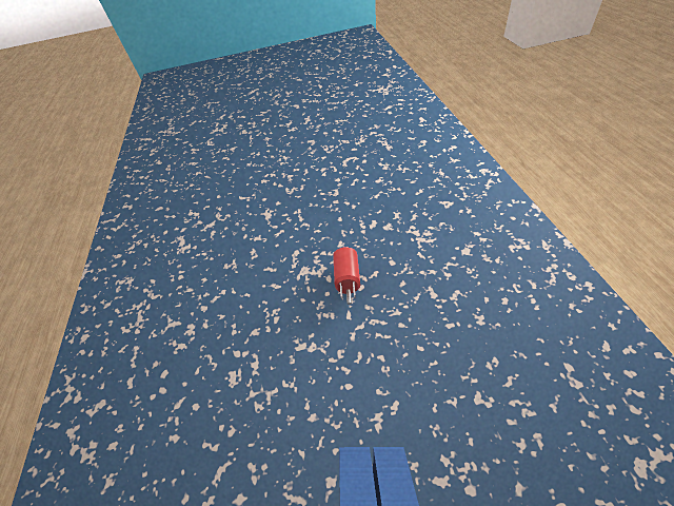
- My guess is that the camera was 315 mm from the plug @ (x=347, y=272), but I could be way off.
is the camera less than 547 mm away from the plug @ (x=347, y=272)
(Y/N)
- Y.
